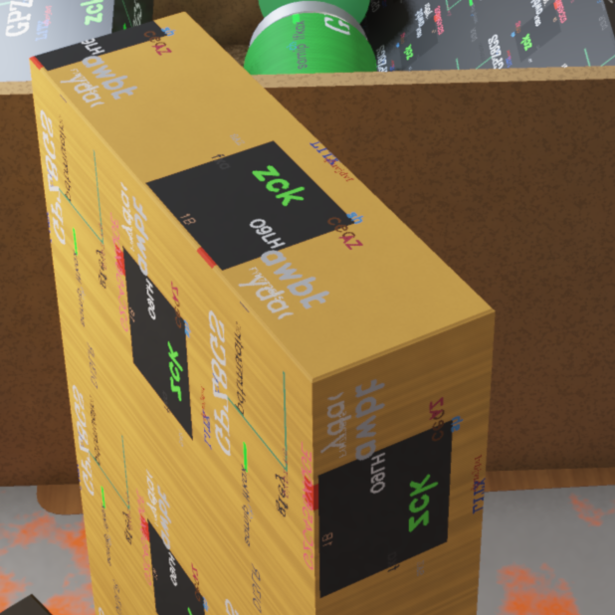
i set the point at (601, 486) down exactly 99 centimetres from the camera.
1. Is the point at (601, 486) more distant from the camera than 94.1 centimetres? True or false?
true
